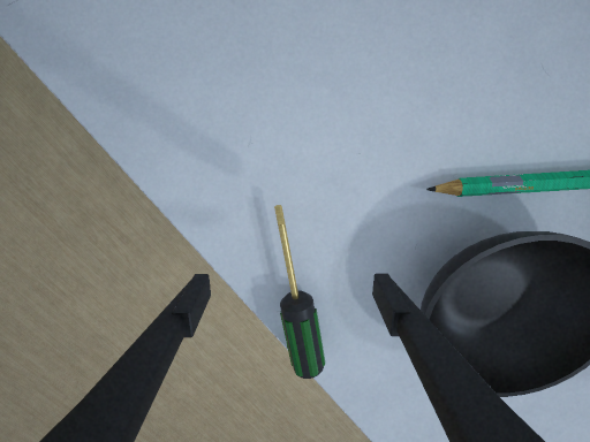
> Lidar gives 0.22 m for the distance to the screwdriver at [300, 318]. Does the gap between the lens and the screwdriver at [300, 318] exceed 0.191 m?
yes
